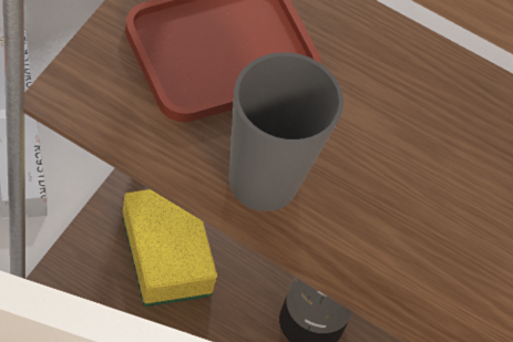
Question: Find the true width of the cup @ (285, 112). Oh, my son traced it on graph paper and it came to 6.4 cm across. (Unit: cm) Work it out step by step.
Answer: Physical size ≈ 6.4 cm (given)
No estimate is needed, so the answer is 6.4 cm.
